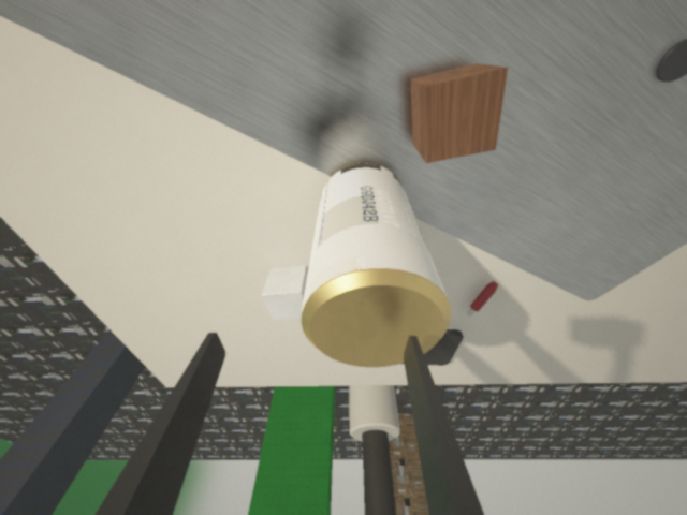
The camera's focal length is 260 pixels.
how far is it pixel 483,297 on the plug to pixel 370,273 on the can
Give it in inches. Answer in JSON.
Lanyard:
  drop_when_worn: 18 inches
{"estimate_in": 8.5}
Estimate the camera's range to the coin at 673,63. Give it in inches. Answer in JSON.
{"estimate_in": 6}
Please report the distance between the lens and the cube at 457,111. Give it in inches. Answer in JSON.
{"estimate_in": 5.3}
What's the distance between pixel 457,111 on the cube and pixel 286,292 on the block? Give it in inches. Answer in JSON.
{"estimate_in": 6.9}
